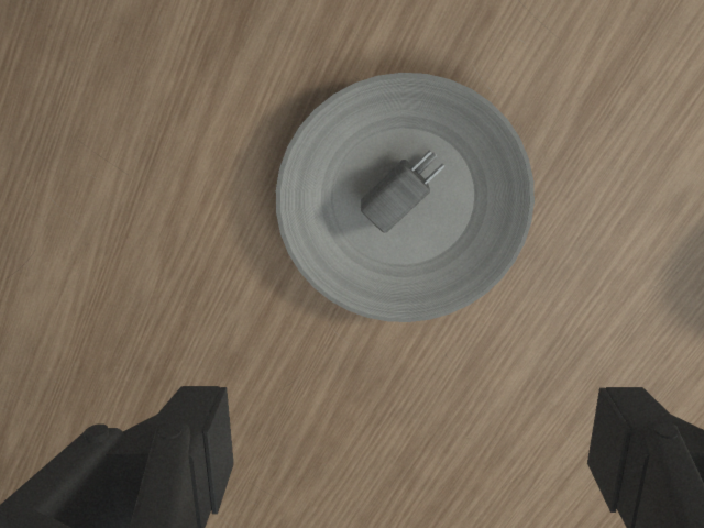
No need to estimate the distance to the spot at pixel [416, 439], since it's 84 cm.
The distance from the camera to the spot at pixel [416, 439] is 84 cm.
